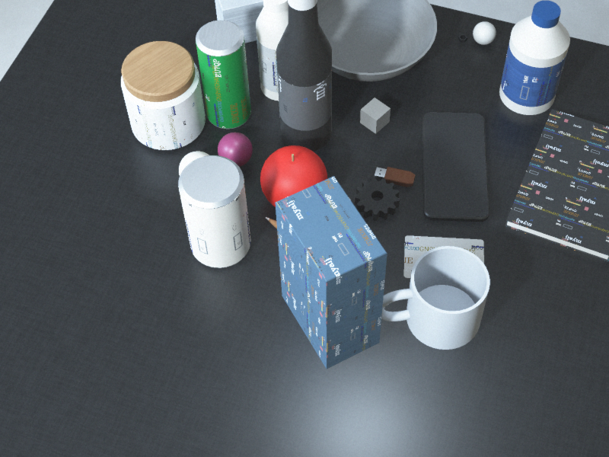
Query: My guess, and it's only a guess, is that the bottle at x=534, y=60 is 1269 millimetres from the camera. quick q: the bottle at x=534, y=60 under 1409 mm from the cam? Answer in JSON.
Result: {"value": true}
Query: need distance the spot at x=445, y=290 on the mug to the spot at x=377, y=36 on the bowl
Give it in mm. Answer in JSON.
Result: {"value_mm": 371}
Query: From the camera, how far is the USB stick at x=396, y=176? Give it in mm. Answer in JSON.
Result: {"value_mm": 1210}
